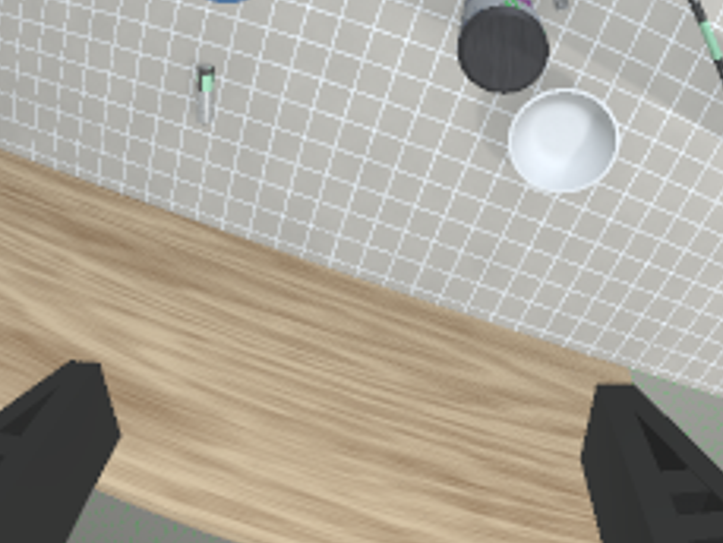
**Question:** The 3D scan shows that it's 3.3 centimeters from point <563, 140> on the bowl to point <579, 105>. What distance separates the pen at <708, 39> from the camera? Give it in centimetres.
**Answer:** About 40.8 centimeters.

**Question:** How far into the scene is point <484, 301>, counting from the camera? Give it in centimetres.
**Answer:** About 58.9 centimeters.

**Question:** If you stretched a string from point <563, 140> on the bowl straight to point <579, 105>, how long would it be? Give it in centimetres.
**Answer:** 3.3 centimeters.

